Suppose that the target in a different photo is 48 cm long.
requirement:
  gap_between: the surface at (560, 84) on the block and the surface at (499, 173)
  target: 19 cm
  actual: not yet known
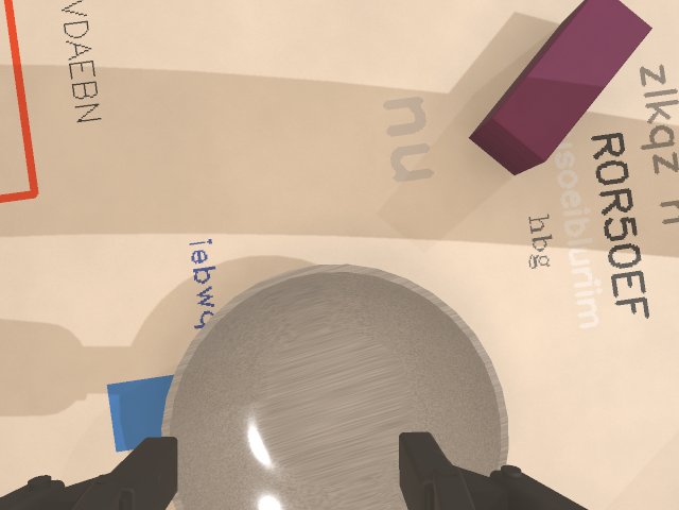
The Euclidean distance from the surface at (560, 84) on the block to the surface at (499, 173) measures 4.6 cm.
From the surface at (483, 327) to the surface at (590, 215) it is 7.5 cm.
